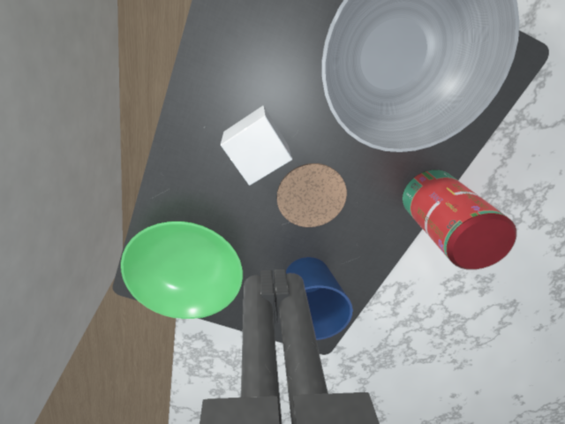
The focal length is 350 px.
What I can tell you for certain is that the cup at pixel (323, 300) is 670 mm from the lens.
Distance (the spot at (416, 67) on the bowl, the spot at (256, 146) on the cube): 255 mm
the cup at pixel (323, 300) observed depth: 670 mm
